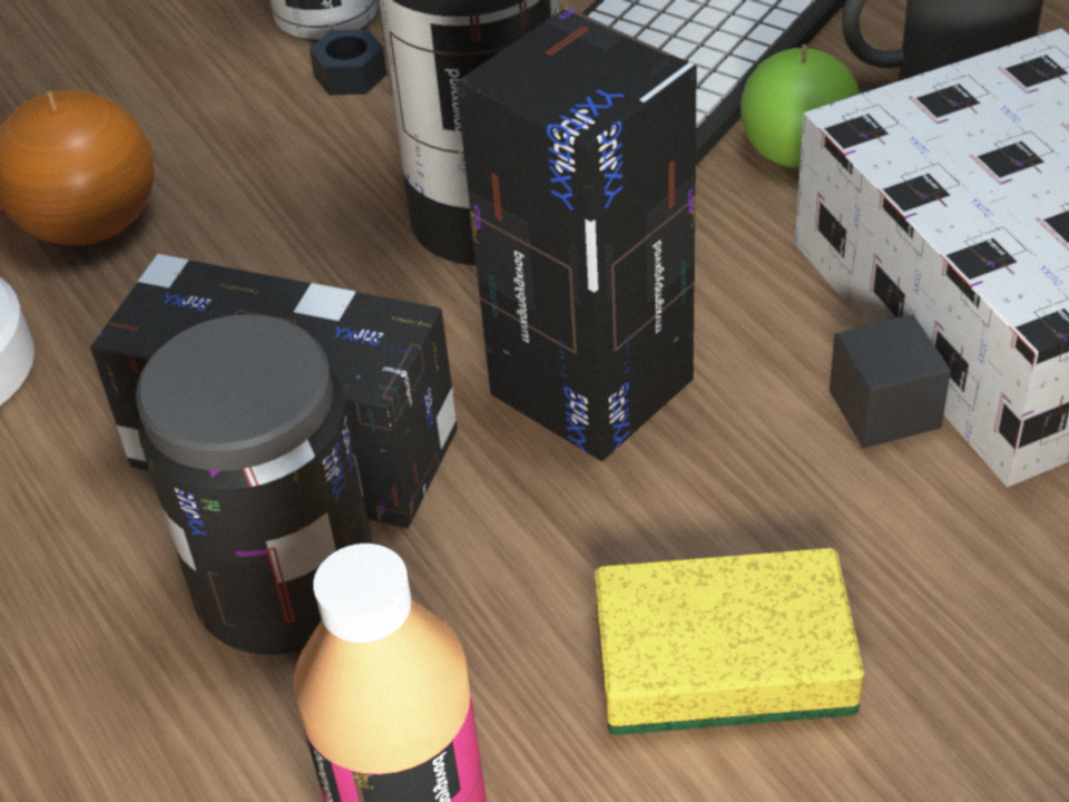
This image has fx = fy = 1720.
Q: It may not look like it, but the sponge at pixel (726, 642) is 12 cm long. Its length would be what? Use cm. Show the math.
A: True size: about 12.0 cm, as given
So the length is 12.0 cm.
